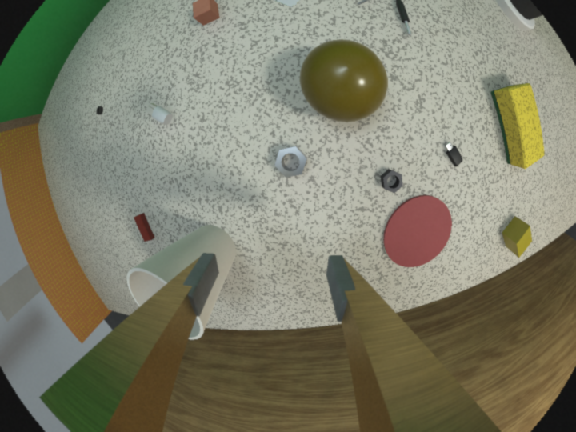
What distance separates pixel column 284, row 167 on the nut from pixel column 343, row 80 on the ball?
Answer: approximately 3.8 inches
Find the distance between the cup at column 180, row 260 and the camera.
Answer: approximately 5.9 inches
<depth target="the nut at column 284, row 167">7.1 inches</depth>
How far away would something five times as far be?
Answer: 35.5 inches
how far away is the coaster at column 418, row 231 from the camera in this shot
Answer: approximately 7.4 inches
